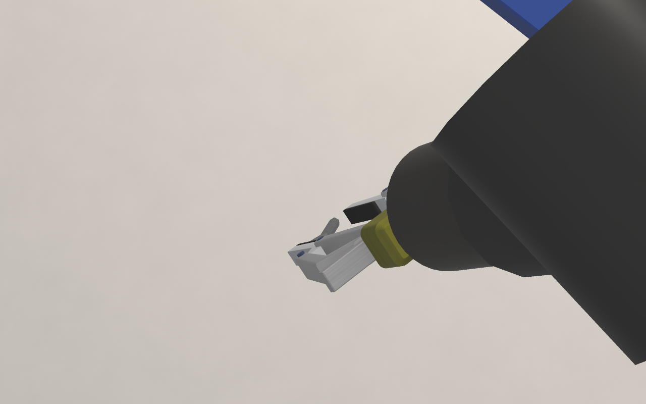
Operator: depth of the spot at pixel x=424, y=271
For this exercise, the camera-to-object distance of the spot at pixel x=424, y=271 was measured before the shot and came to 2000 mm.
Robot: 2000 mm
